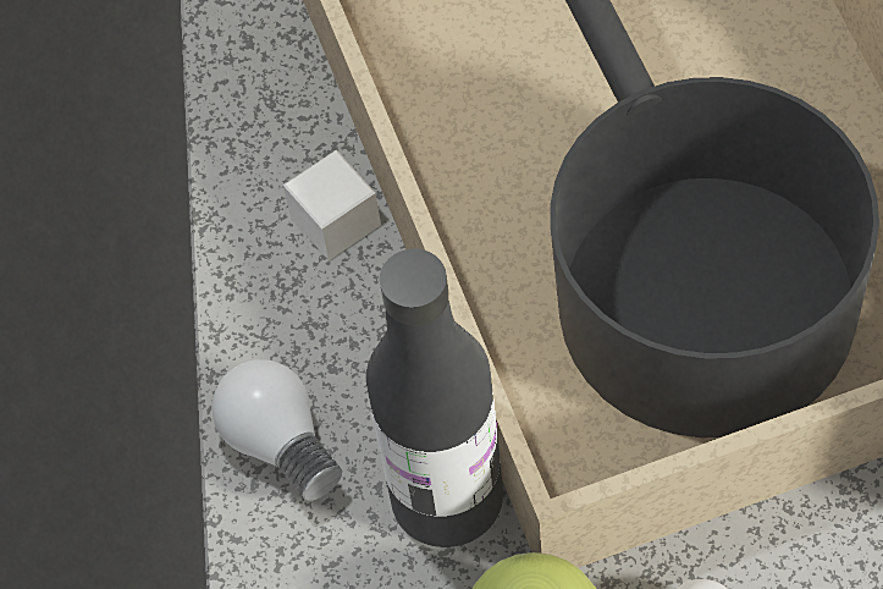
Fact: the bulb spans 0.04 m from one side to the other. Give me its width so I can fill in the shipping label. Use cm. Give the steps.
Actual span = 4.0 cm (your figure)
There's nothing to calculate: the width is 4.0 cm.
